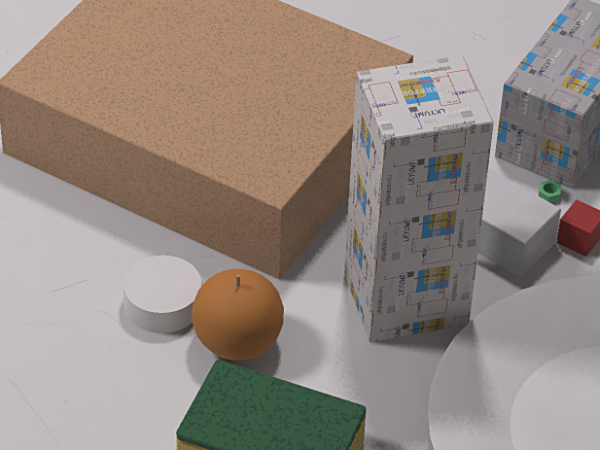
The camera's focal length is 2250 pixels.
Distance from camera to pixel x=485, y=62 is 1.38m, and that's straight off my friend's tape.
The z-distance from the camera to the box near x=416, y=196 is 1.15m.
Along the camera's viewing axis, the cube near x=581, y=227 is 1.26m out.
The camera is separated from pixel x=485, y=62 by 1.38m.
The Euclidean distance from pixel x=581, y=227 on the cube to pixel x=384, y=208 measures 0.16m.
